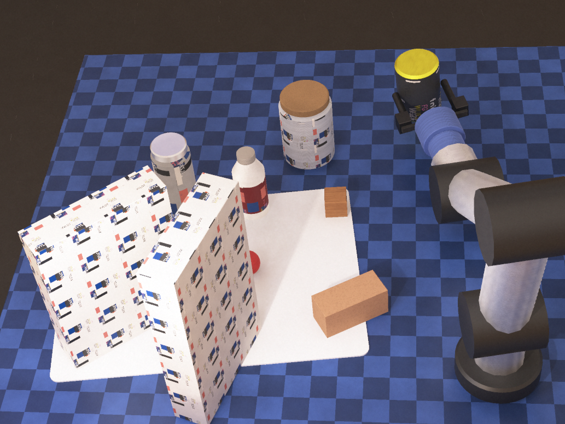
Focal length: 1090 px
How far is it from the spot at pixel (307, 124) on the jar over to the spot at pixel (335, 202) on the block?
0.14 m

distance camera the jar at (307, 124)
1.81 m

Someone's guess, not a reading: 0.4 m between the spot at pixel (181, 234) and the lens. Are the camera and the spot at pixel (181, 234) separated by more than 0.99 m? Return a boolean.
True

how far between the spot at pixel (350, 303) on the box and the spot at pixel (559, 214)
0.45 m

